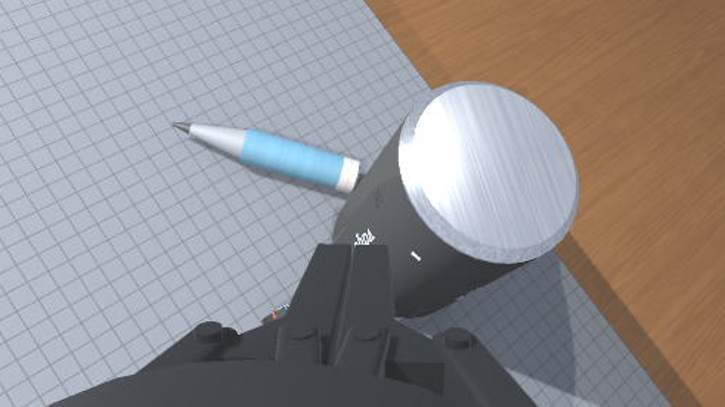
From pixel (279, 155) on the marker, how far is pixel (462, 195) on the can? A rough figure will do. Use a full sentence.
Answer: Pixel (279, 155) on the marker and pixel (462, 195) on the can are 5 inches apart.
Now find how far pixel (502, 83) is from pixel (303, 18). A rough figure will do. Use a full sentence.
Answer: A straight line from pixel (303, 18) to pixel (502, 83) would be 40 inches long.
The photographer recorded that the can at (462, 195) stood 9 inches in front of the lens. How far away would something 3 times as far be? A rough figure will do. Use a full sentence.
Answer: Going by the figure you gave, it's 27 inches.
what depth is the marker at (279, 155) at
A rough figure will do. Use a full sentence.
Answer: The camera sees the marker at (279, 155) at a depth of 13 inches.
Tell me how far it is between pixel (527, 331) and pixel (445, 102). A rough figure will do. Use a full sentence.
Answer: Going straight from pixel (527, 331) to pixel (445, 102) covers 6 inches.
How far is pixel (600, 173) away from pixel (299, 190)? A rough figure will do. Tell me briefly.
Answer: Straight-line distance, pixel (600, 173) to pixel (299, 190): 46 inches.
